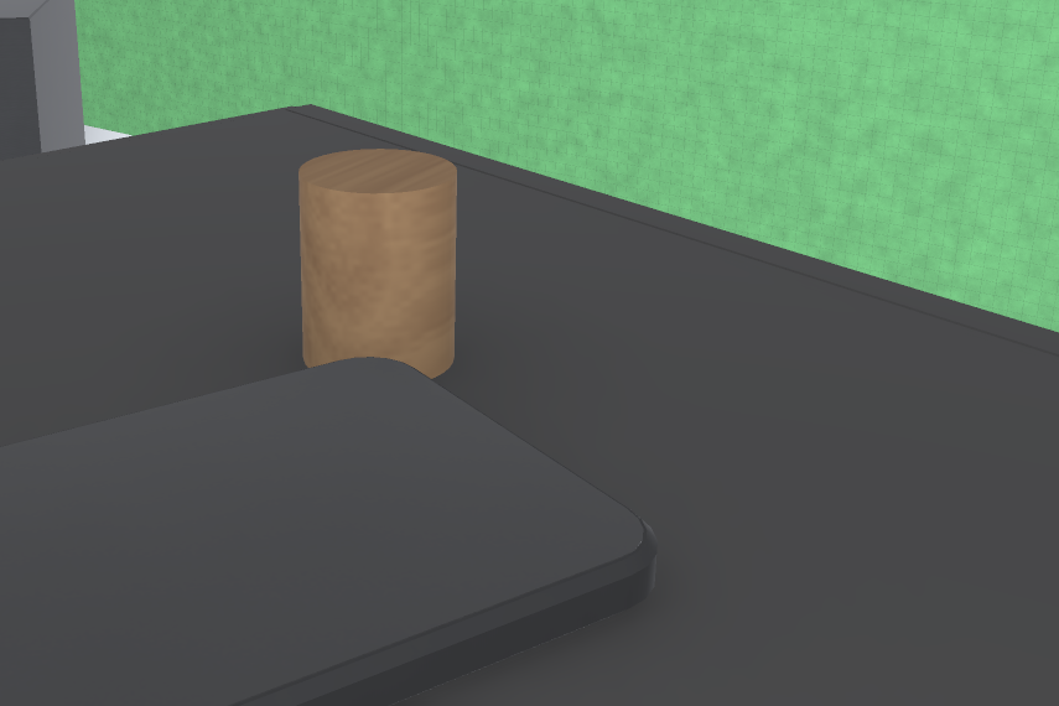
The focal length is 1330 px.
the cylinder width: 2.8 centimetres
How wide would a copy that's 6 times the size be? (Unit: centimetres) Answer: 16.8 centimeters
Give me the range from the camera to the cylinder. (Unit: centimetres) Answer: around 23.6 centimeters
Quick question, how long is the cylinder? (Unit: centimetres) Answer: around 4 centimeters
